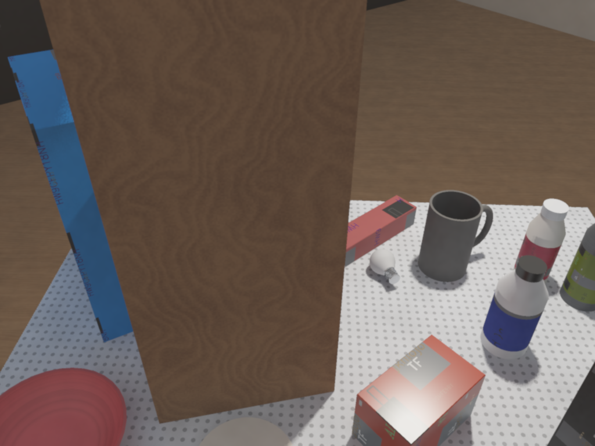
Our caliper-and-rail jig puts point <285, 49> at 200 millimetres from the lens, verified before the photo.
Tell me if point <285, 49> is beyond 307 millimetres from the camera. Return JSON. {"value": false}
